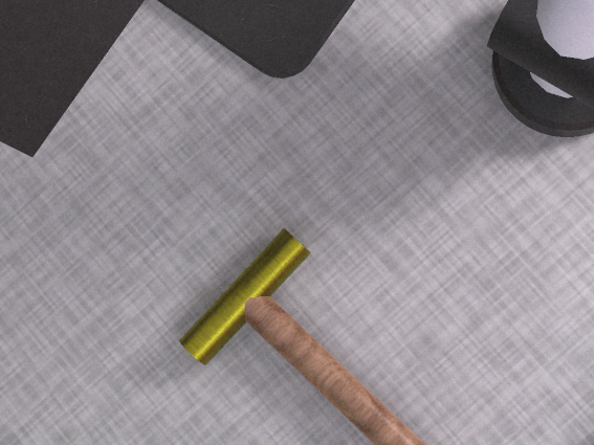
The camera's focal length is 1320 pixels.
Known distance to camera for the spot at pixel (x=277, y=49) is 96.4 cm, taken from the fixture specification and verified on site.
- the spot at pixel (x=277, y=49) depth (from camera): 96.4 cm.
